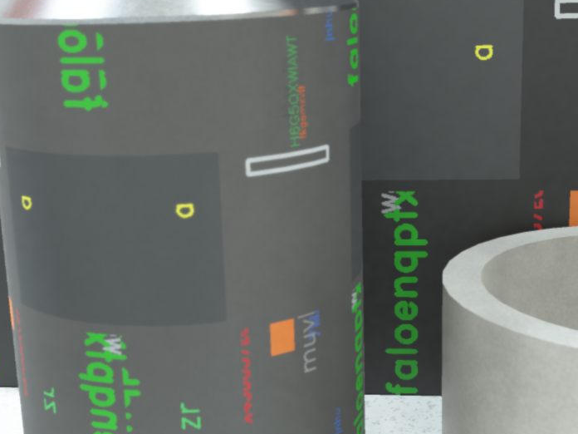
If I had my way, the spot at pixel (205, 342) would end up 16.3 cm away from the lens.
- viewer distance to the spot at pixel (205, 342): 18.2 cm
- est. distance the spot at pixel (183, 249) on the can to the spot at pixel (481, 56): 10.7 cm
